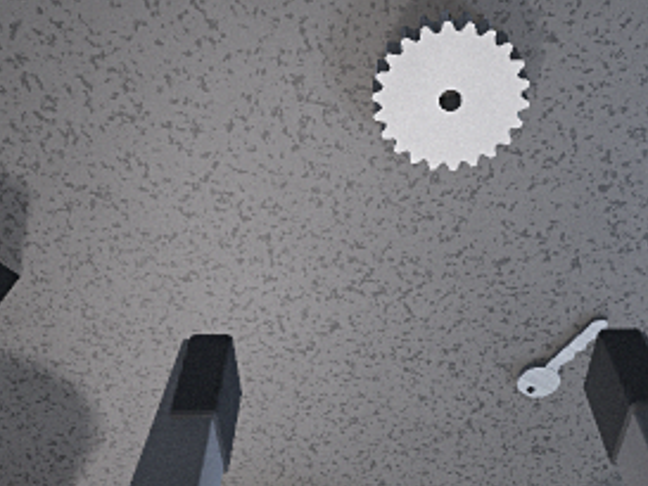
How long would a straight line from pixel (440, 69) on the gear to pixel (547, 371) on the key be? roughly 14.9cm
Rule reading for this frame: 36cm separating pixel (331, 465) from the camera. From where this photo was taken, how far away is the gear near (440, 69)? roughly 22cm
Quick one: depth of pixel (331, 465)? 36cm
